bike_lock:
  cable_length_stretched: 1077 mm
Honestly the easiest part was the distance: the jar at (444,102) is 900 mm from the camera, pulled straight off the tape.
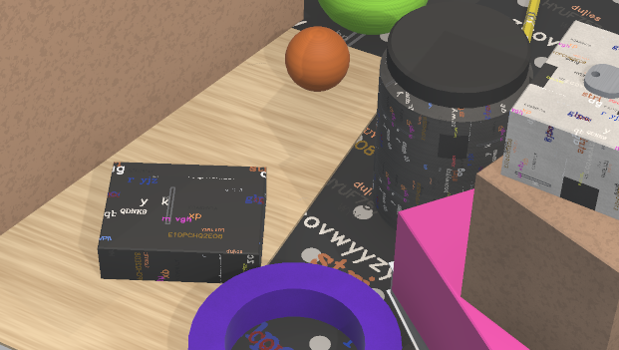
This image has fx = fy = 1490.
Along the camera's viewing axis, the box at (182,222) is 955 mm out.
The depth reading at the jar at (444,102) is 900 mm.
